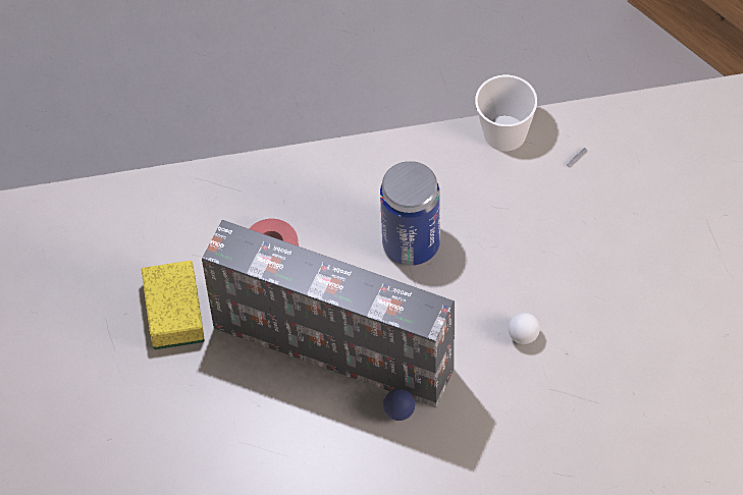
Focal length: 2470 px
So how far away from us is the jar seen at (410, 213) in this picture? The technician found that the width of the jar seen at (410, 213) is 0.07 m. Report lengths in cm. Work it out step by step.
Physical size = 7.0 cm (as stated)
Endpoints: (381, 213), (439, 213)
Apparent size = 439 − 381 = 58 px
Distance = focal length × physical size / apparent size = 2470 × 7.0 / 58 = 298.1 cm
